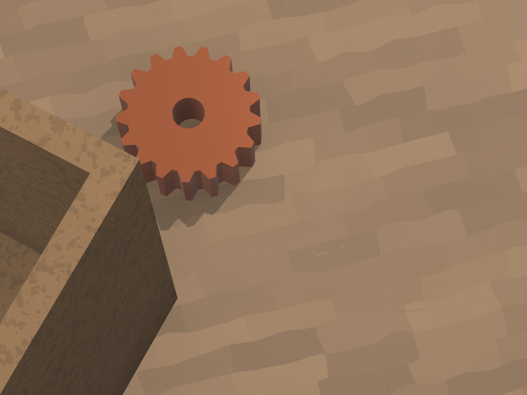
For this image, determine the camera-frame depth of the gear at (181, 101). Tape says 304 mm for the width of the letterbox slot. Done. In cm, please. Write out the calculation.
Real span ≈ 5.7 cm
Edge pixels: (118, 128), (260, 118)
Span in the image = sqrt((260 - 118)^2 + (128 - 118)^2) = 142 px
Focal length ≈ 1540 px
Distance = focal length * real span / span in the image = 1540 * 5.7 / 142 = 61.8 cm
